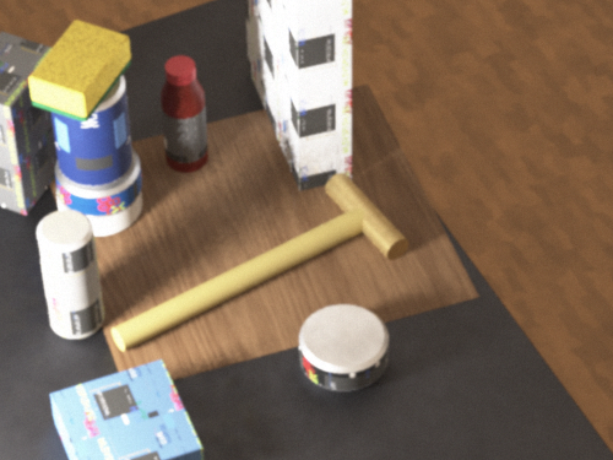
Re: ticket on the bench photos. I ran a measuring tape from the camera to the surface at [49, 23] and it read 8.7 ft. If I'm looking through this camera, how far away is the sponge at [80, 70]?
5.2 ft
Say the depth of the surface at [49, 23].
8.7 ft
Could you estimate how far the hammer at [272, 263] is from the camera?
5.4 ft
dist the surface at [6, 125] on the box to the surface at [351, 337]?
1 ft
